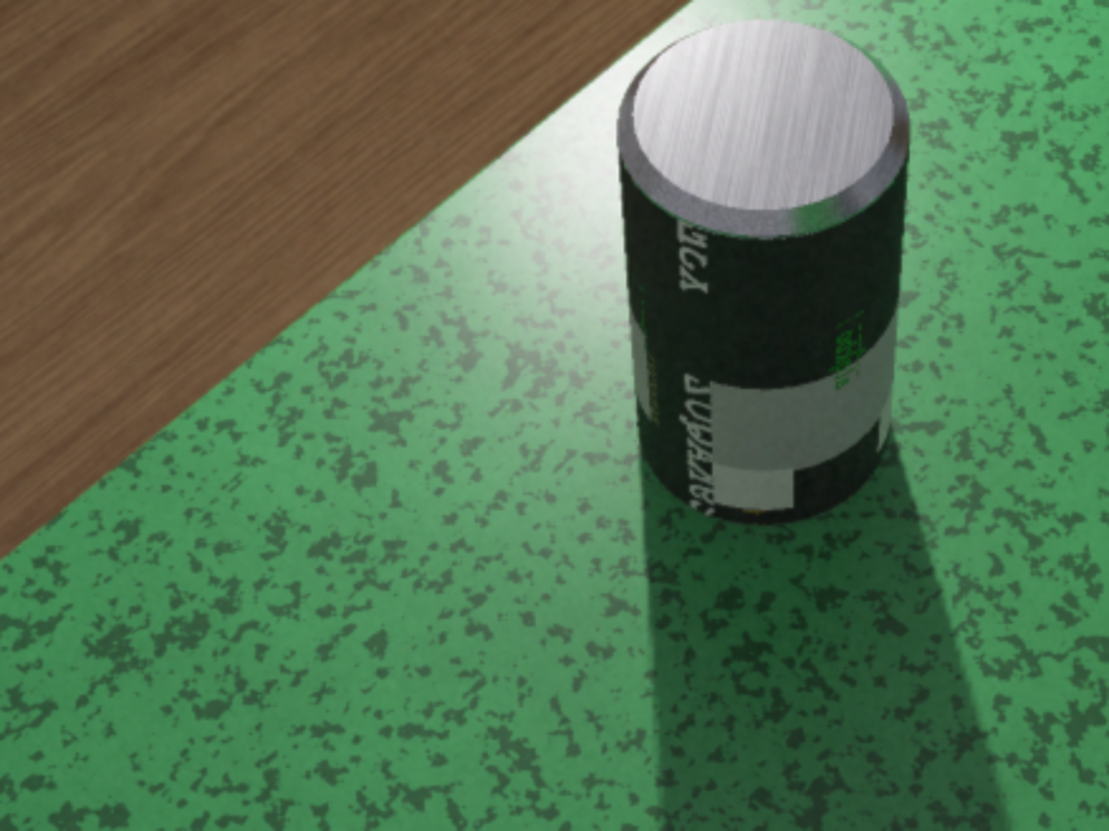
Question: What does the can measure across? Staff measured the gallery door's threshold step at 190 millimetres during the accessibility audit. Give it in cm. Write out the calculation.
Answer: Depth ≈ 54.5 cm
Edge pixels: (627, 274), (900, 274)
Size in the image = 900 − 627 = 273 px
Focal length ≈ 2360 px
Actual size = depth × size in the image / focal length = 54.5 × 273 / 2360 = 6.3 cm
